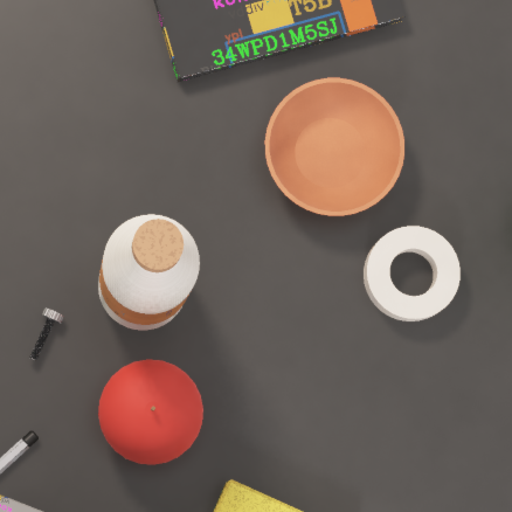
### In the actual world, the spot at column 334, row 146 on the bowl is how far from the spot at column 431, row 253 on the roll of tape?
It's about 0.1 metres.

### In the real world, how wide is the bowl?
Looks like 0.09 metres.

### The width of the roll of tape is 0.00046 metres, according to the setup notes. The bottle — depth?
Around 1.56 metres.

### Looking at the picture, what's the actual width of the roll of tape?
0.00046 metres can't be right. It looks like about 0.06 metres.

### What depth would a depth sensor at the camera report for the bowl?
Looks like 1.78 metres.

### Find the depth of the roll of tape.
The depth is 1.75 metres.

